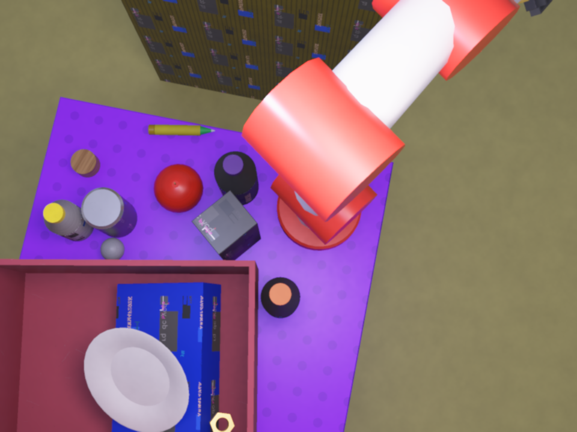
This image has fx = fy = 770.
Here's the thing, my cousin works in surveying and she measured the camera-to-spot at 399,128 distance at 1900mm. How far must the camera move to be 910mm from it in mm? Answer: 990mm.
